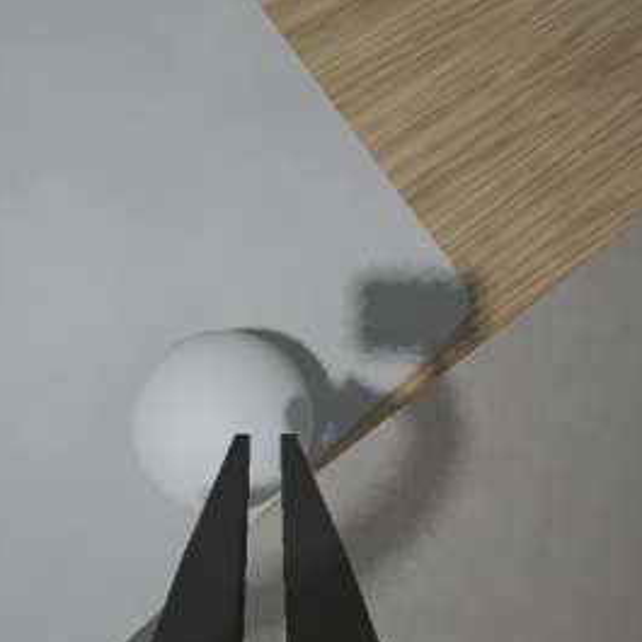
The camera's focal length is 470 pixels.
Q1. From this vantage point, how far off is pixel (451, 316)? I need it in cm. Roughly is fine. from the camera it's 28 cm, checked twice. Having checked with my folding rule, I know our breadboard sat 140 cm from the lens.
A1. 28 cm

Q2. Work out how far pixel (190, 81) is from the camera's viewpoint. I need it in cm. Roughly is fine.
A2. roughly 23 cm

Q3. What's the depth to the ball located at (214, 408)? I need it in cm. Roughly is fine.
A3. roughly 16 cm

